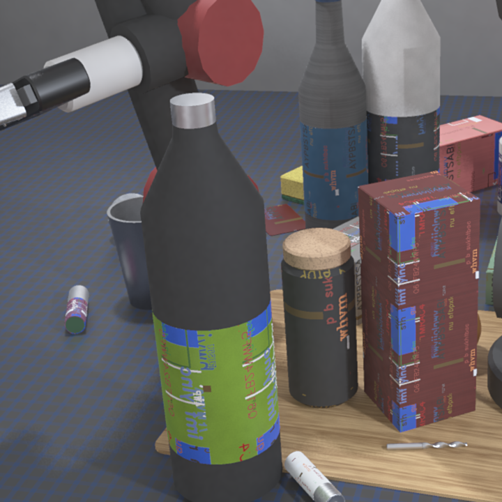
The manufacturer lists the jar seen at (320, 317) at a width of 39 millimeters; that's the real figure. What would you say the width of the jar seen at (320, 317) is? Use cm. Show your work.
Actual size ≈ 3.9 cm (from the question)
Answer: 3.9 cm
